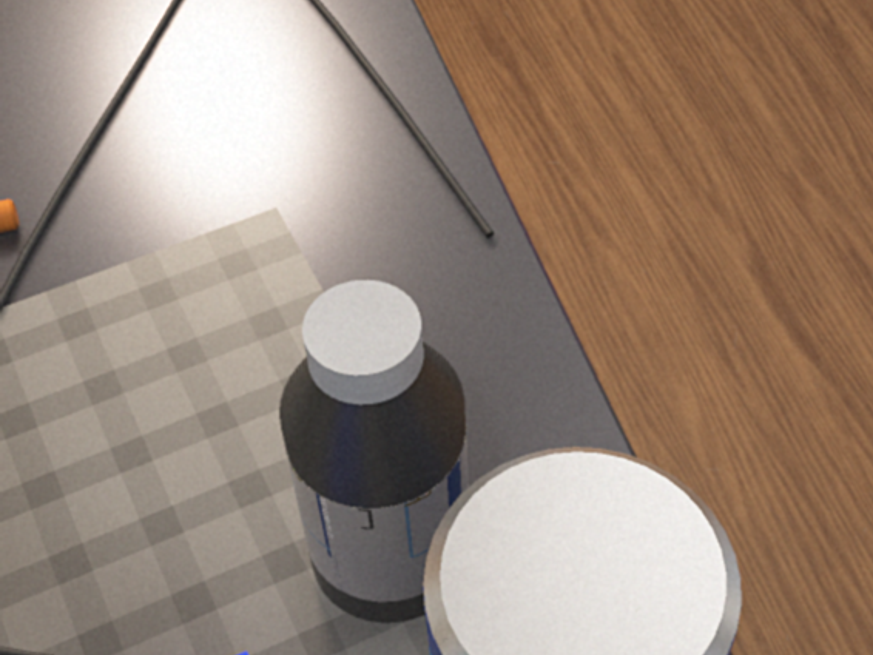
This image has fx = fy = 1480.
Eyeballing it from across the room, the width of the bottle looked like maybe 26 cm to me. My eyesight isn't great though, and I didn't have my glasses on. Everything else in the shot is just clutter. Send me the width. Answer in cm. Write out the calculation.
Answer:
Distance from the camera ≈ 40.0 cm
Endpoints: (287, 456), (466, 446)
Size in pixels = √((466 - 287)² + (456 - 446)²) = 179 px
Physical size = distance from the camera × size in pixels / focal length = 40.0 × 179 / 1480 = 4.8 cm
